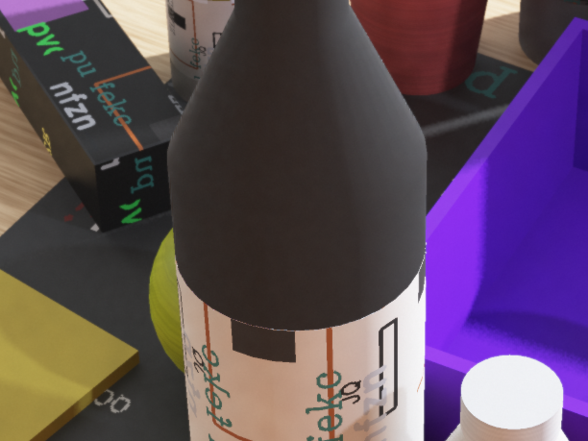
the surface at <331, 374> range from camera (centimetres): 65
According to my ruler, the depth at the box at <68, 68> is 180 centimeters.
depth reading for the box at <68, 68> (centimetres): 180
